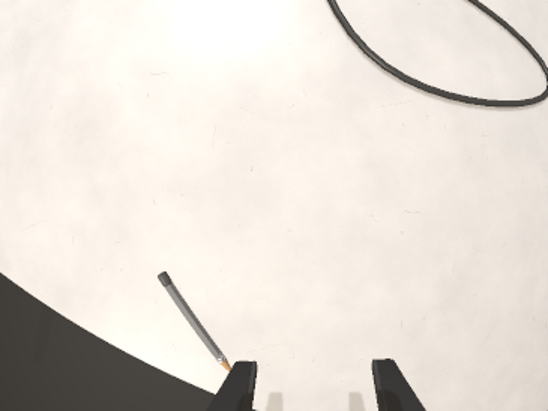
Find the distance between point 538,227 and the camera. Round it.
Approximately 9 inches

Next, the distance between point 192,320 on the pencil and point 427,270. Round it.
Approximately 7 inches

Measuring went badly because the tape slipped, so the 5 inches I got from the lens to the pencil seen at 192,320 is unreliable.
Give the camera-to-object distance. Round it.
Approximately 8 inches

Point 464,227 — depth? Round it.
Approximately 9 inches

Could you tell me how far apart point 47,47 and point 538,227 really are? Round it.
Approximately 16 inches

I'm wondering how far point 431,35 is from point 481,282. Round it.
Approximately 8 inches

